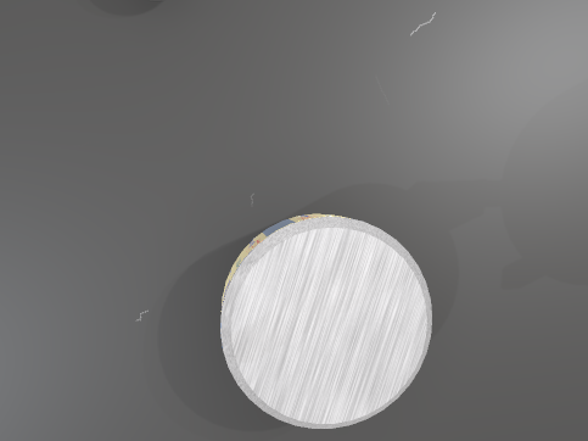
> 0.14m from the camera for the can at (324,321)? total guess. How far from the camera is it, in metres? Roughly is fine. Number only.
0.18
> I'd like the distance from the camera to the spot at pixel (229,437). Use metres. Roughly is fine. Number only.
0.21
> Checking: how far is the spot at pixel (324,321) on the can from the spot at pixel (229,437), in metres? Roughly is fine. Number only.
0.08
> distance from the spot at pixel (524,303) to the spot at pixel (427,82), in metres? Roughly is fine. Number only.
0.12
